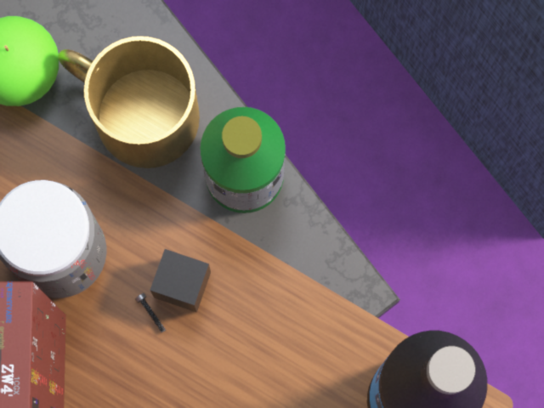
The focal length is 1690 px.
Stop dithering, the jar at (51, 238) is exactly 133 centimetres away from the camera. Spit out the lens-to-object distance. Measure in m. 1.33 meters
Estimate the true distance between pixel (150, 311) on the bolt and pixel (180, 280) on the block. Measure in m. 0.06 meters
